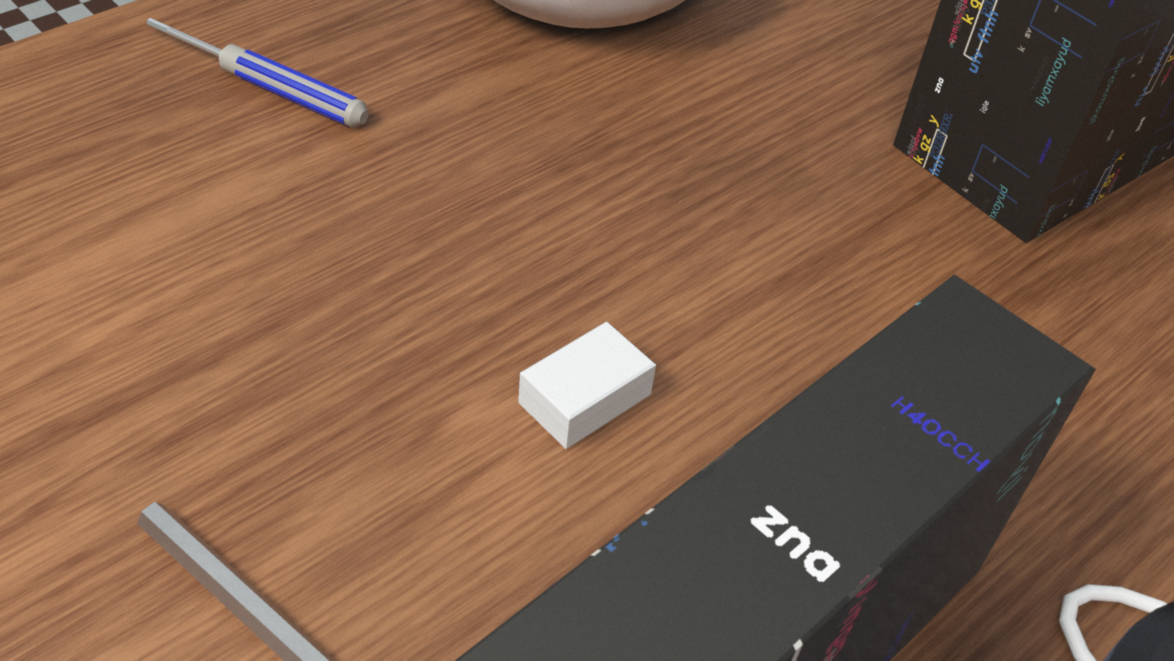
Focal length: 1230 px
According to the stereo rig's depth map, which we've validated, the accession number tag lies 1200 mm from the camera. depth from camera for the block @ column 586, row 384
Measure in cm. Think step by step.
True span ≈ 3.6 cm
Edges: (533, 417), (637, 349)
Apparent span = √((637 − 533)² + (417 − 349)²) = 124 px
Depth = focal length × true span / apparent span = 1230 × 3.6 / 124 = 35.7 cm
